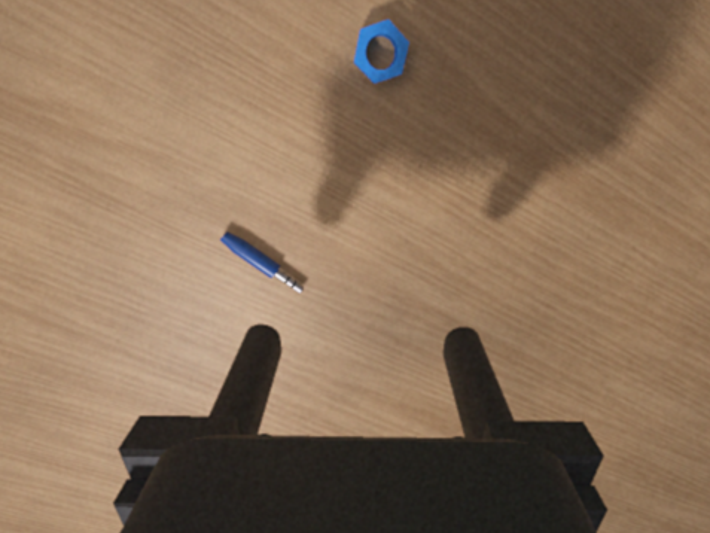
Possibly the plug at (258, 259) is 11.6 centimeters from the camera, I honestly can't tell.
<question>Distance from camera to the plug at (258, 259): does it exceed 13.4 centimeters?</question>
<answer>yes</answer>
